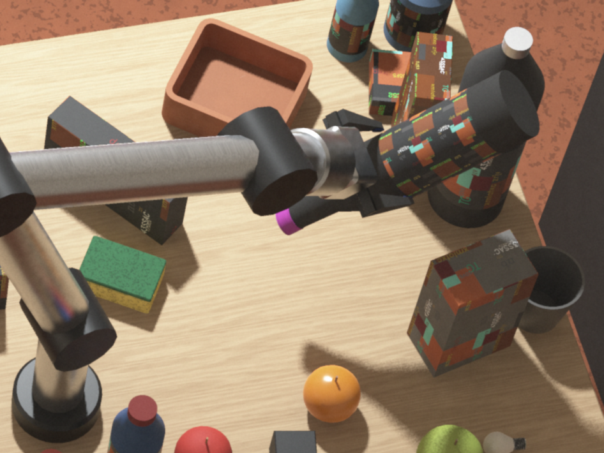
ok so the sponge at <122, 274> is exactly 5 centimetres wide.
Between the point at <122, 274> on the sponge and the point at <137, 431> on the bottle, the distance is 21 centimetres.
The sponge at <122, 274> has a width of 5 centimetres.
